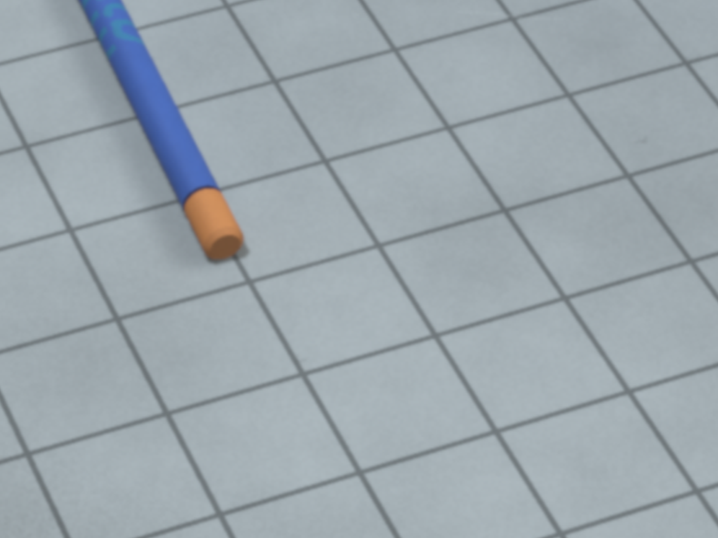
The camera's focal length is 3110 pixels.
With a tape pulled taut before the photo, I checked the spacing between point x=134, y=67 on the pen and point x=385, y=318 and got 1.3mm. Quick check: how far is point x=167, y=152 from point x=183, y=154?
4mm.
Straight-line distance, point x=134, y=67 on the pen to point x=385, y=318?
1.3mm can't be right. It looks like about 74mm.
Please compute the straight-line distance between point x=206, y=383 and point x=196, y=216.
36mm.
